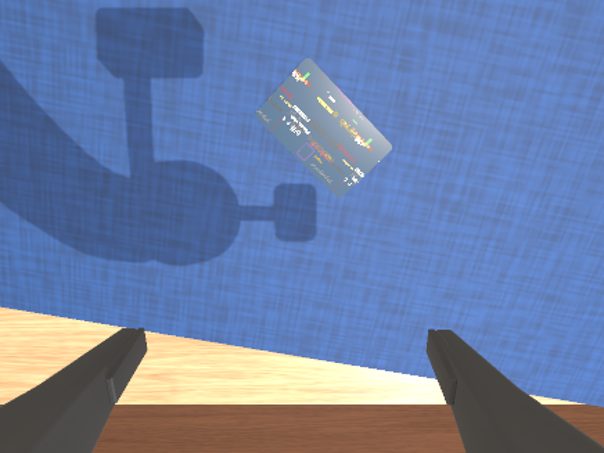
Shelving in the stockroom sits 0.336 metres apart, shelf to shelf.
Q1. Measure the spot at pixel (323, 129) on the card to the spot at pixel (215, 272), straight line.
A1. 0.14 metres

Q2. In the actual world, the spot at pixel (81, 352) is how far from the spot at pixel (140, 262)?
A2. 0.109 metres

